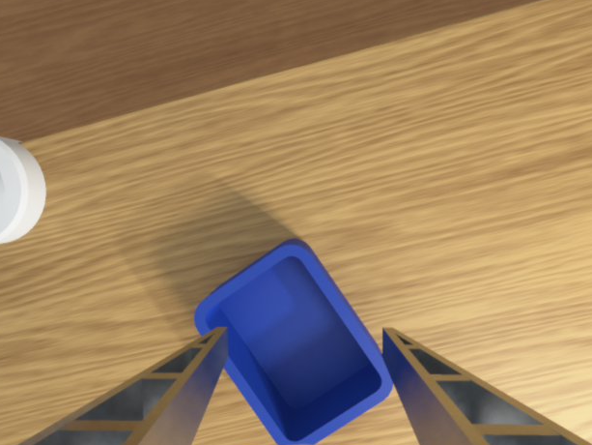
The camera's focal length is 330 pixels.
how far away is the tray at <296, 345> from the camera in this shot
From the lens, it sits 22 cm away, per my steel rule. It's 22 cm, as stated.
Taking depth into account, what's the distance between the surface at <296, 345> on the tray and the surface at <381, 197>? It comes to 11.4 cm.
